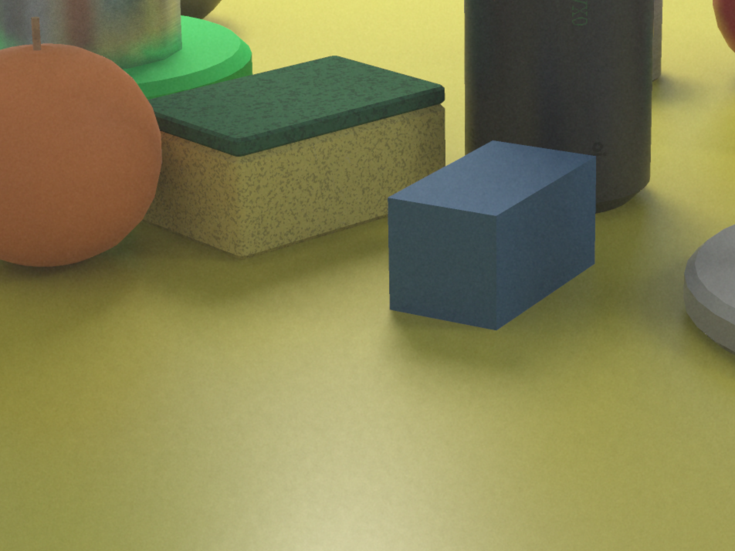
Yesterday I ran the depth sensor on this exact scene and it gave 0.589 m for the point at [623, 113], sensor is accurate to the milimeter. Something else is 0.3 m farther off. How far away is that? That comes to 0.889 m.
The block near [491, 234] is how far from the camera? The block near [491, 234] sits 0.519 m from the camera.
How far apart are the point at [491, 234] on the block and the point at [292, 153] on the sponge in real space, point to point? The 3D distance between the point at [491, 234] on the block and the point at [292, 153] on the sponge comes to 0.072 m.
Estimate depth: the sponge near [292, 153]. The range from the camera to the sponge near [292, 153] is 0.572 m.
